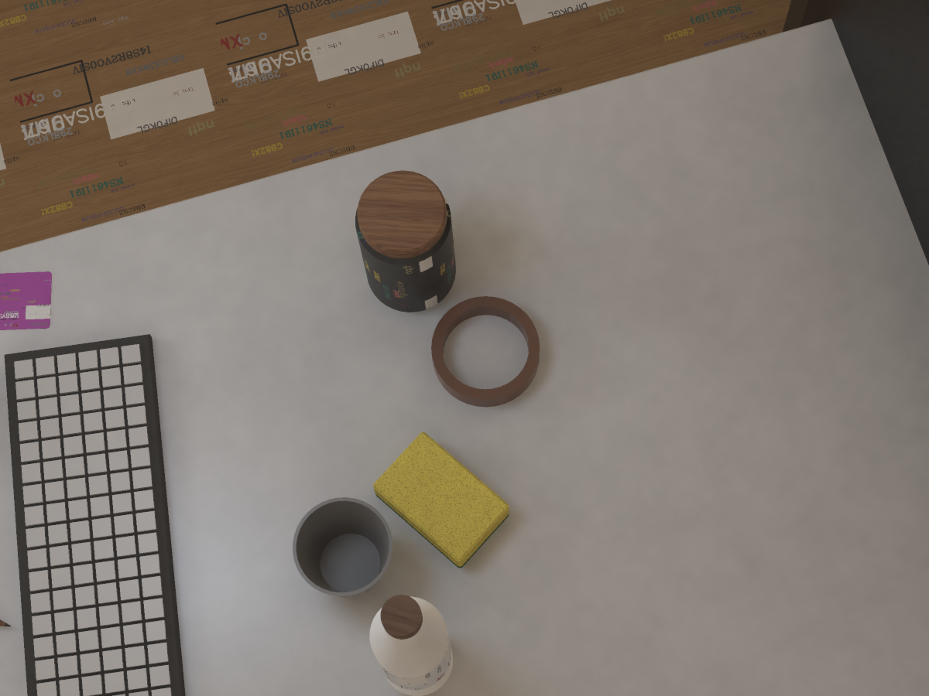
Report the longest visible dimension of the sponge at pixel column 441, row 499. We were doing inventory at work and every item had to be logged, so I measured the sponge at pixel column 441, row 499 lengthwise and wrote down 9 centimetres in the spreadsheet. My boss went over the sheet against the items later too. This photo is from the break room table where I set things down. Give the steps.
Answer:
Real size = 9.0 cm (from the question)
So the length is 9.0 cm.
